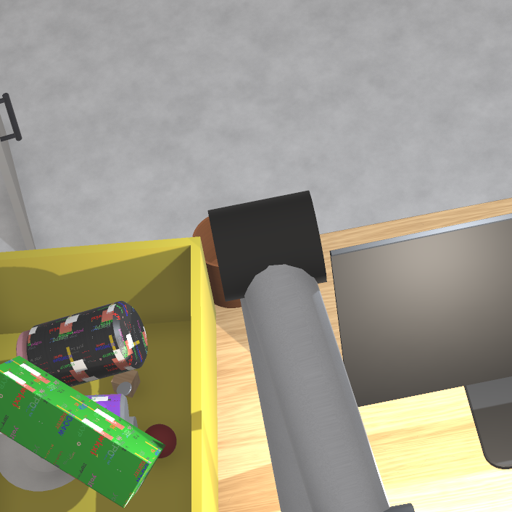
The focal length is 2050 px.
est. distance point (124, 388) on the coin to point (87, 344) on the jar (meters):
0.07
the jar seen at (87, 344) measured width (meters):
0.08
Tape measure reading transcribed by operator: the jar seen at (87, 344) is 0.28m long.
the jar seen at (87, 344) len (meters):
0.28
